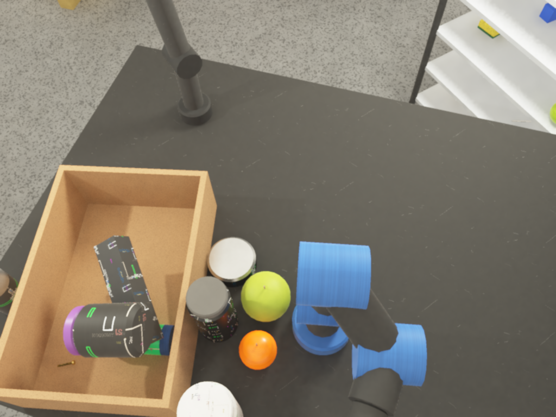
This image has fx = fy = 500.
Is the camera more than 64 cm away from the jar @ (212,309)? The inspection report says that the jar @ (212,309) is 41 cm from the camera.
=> no
